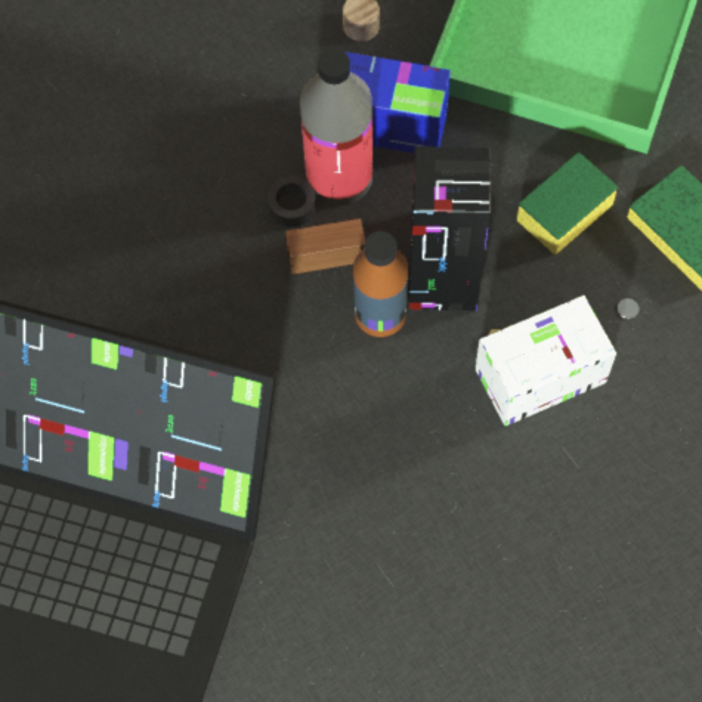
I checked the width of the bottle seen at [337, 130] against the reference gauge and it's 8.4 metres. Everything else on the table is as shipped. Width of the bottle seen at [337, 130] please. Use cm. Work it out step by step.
8.4 metres can't be right, so I'll go by the picture.
Depth ≈ 148.3 cm
Endpoints: (302, 127), (371, 127)
Apparent size = 371 − 302 = 69 px
Focal length ≈ 1530 px
True size = depth × apparent size / focal length = 148.3 × 69 / 1530 = 6.7 cm
